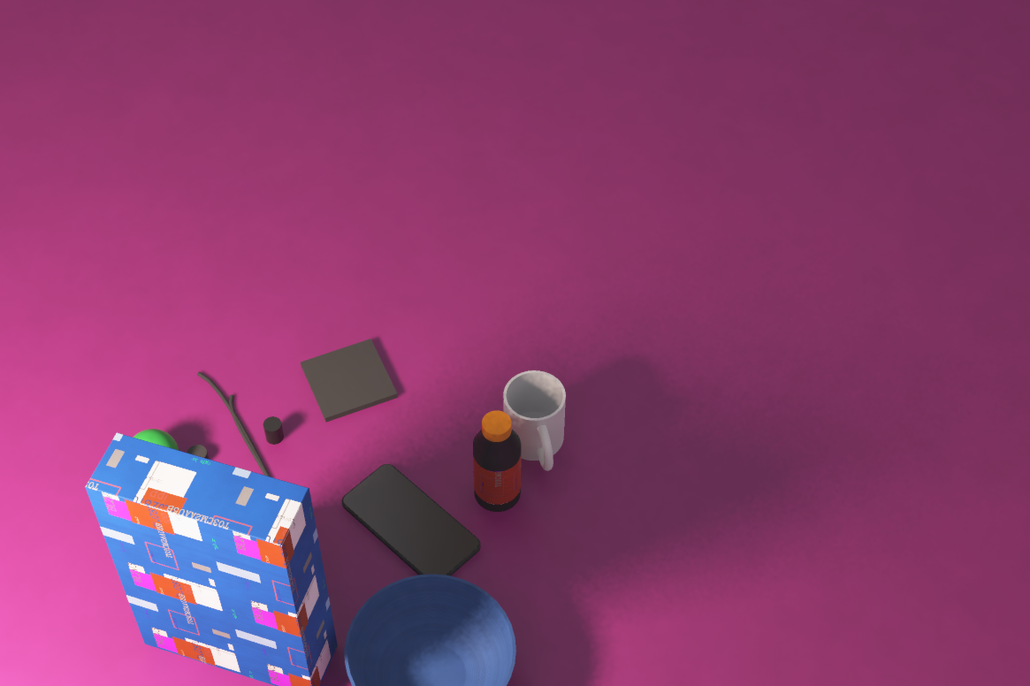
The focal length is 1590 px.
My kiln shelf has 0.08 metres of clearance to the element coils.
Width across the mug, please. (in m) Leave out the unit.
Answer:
0.06
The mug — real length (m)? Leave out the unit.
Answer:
0.1
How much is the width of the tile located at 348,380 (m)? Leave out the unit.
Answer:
0.09
